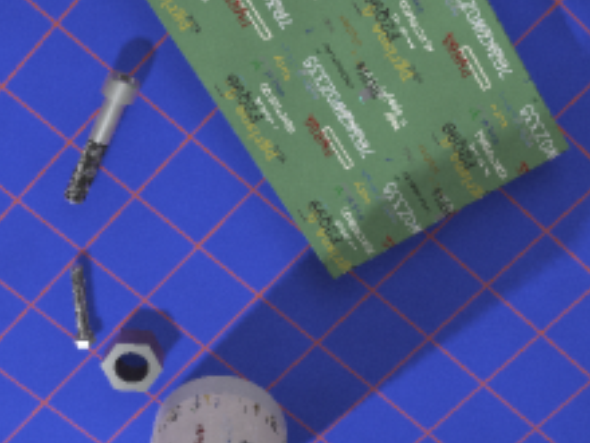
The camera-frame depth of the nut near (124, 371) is 46.5cm.
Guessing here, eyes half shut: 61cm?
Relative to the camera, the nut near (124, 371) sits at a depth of 46.5cm.
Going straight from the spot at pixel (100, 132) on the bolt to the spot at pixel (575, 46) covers 21.3cm.
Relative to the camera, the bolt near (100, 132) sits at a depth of 40.7cm.
